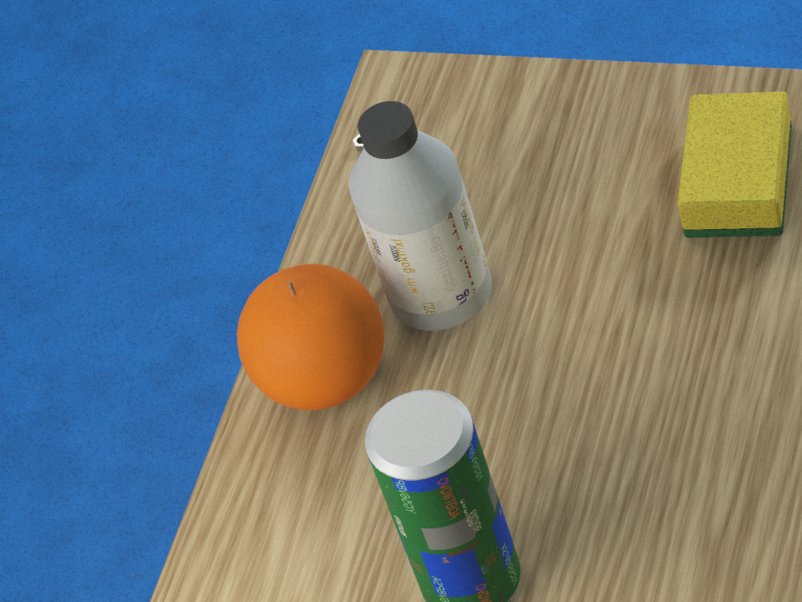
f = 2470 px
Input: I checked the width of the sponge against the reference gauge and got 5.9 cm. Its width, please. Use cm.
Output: 5.9 centimetres
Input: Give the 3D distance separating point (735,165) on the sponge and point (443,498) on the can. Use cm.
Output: 31.5 centimetres
